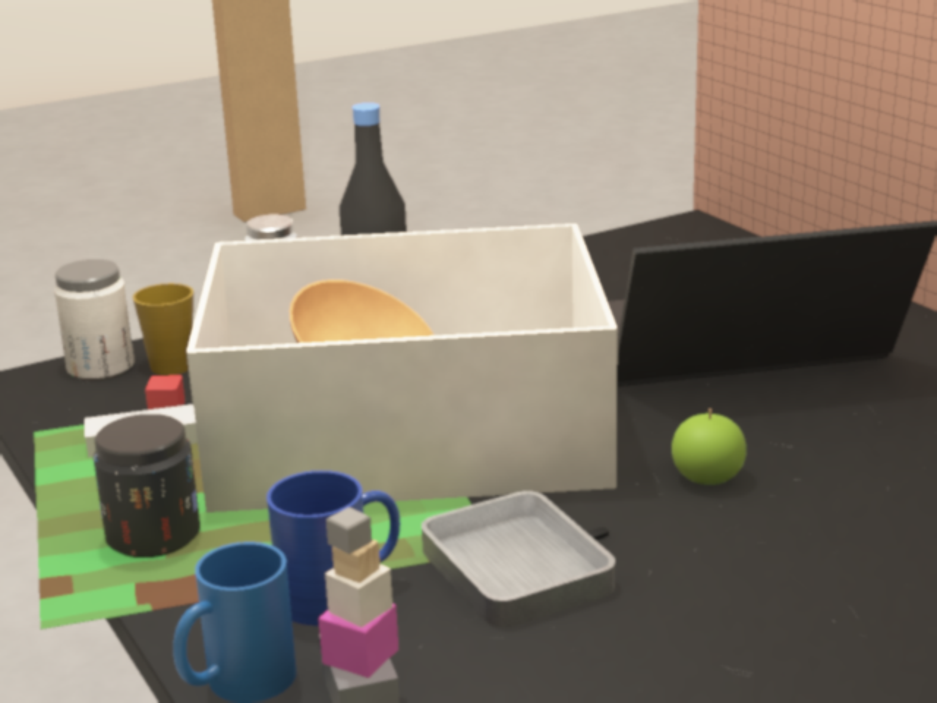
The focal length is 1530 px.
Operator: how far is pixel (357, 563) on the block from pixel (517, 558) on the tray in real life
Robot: A string stretched from pixel (517, 558) on the tray to pixel (357, 563) on the block would measure 11 in.
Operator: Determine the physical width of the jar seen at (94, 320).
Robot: Width-wise, the jar seen at (94, 320) comes in at 3 in.
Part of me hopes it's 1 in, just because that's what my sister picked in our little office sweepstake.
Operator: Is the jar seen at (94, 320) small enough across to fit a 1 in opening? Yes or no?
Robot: No
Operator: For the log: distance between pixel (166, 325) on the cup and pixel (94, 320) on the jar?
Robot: Pixel (166, 325) on the cup and pixel (94, 320) on the jar are 3 in apart.
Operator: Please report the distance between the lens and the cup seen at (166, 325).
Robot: In camera coordinates, the cup seen at (166, 325) has a depth of 69 in.
